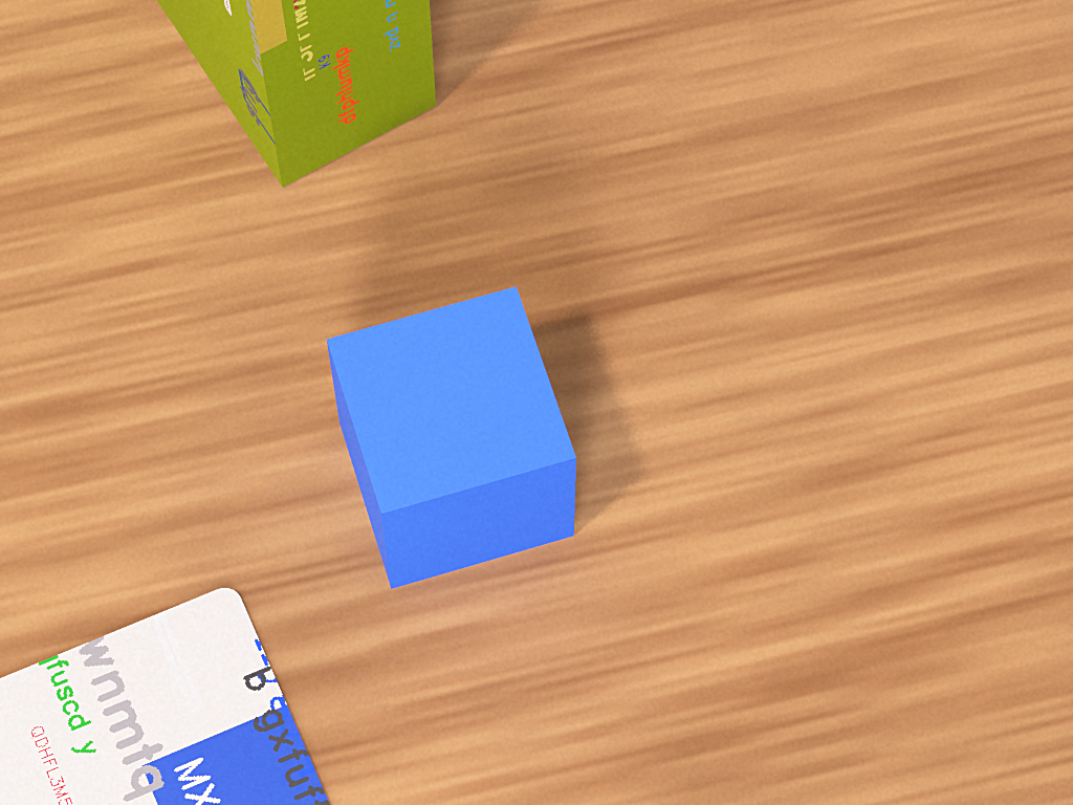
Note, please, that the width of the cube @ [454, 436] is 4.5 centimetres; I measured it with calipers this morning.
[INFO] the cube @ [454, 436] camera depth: 53.8 centimetres
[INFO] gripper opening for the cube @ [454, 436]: 4.5 centimetres
